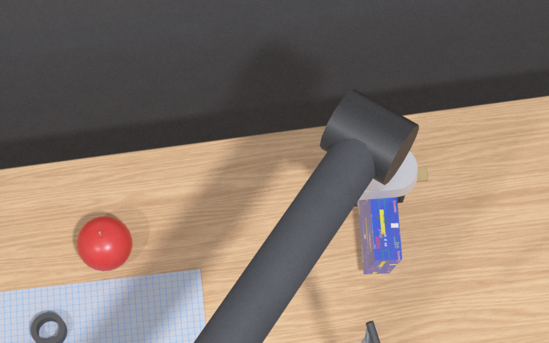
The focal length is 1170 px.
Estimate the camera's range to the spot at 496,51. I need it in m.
2.093

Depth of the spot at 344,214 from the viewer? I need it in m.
1.253

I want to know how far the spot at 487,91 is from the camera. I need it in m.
2.242

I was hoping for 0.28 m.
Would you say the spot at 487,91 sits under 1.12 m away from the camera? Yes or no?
no

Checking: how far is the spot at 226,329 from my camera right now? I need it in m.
1.172

